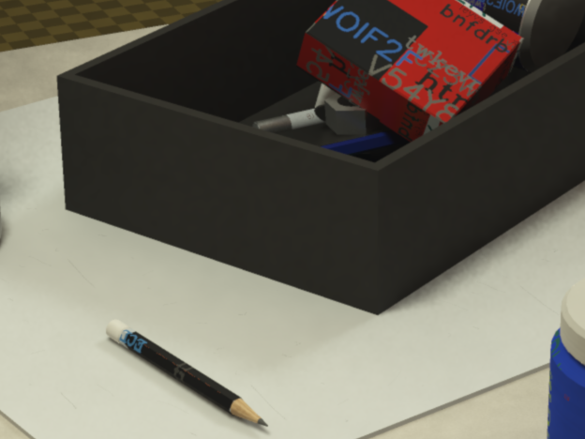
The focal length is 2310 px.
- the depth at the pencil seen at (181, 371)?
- roughly 103.1 cm
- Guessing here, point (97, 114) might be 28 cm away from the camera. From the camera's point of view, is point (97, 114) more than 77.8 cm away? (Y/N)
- Y
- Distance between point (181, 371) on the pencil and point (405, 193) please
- roughly 14 cm
